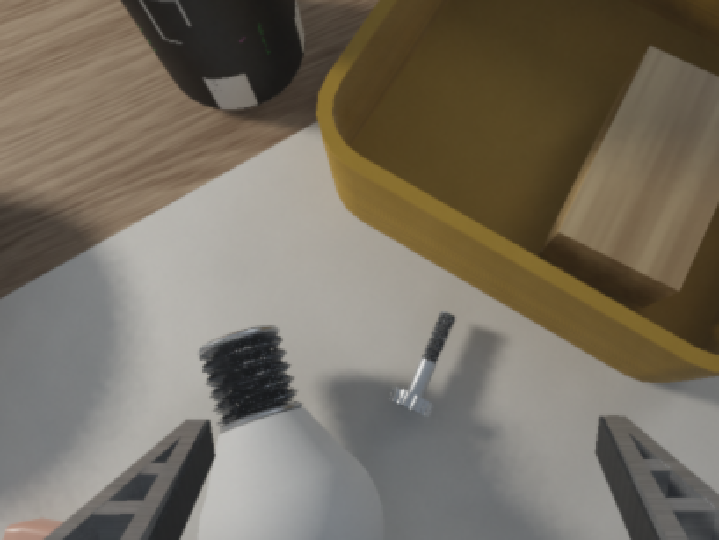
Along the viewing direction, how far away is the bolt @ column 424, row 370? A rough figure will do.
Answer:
21 cm.
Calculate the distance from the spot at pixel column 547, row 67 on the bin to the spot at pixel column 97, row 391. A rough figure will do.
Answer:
20 cm.
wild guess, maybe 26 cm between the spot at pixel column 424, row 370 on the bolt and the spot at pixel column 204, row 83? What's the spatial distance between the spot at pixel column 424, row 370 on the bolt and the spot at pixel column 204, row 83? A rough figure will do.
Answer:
12 cm.
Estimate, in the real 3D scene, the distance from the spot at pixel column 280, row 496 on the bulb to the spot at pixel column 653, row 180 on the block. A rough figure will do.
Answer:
14 cm.
